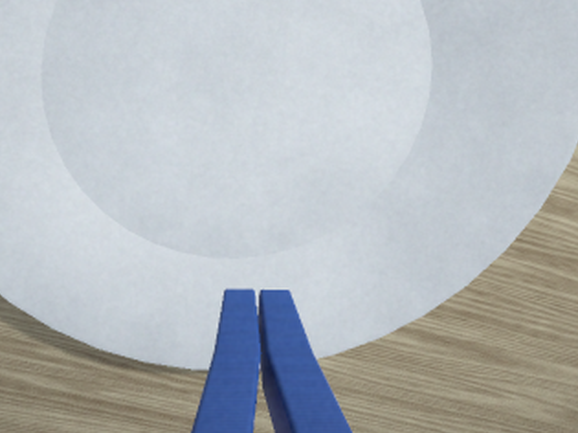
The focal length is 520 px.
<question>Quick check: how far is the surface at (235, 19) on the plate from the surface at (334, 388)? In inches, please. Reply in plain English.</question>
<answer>The Euclidean distance from the surface at (235, 19) on the plate to the surface at (334, 388) measures 8 inches.</answer>
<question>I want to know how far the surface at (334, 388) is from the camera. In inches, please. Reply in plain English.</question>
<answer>In camera coordinates, the surface at (334, 388) has a depth of 11.7 inches.</answer>
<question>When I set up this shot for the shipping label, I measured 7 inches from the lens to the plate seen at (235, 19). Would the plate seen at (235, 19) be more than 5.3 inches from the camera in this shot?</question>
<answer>yes</answer>
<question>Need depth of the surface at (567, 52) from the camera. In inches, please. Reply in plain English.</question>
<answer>The surface at (567, 52) is at a depth of 7.6 inches.</answer>
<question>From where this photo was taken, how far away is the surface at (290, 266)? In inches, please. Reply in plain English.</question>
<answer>The surface at (290, 266) has a depth from the camera of 9.4 inches.</answer>
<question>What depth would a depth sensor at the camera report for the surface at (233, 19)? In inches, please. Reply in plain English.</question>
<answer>The z-distance from the camera to the surface at (233, 19) is 7 inches.</answer>
